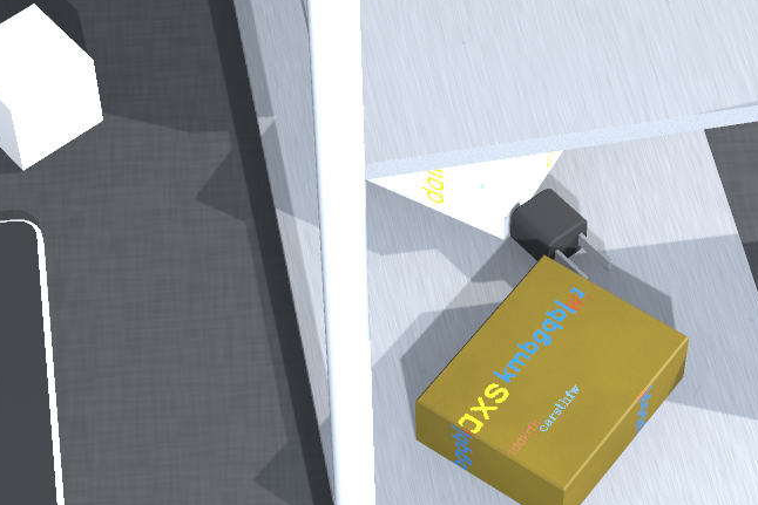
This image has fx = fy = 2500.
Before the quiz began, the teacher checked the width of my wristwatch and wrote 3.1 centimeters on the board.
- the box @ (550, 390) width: 7.1 centimeters
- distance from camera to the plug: 98.7 centimeters
